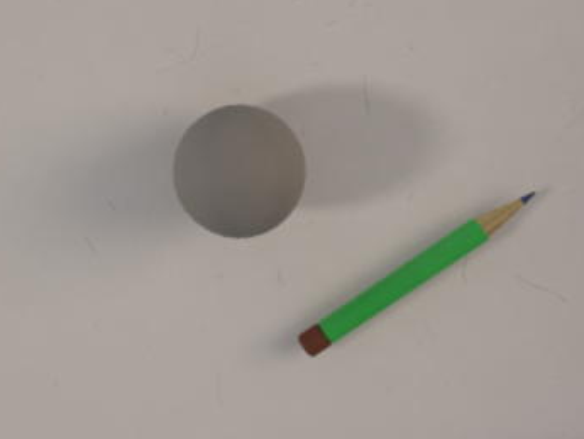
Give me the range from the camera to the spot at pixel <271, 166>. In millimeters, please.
The spot at pixel <271, 166> has a depth from the camera of 220mm.
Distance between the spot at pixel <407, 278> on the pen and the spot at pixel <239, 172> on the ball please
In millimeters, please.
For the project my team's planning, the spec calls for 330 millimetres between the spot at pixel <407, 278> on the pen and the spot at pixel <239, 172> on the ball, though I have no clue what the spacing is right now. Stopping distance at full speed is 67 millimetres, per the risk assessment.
The spot at pixel <407, 278> on the pen and the spot at pixel <239, 172> on the ball are 80mm apart.
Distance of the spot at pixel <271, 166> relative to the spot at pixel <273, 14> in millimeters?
The direct distance between the spot at pixel <273, 14> and the spot at pixel <271, 166> works out to 54mm.
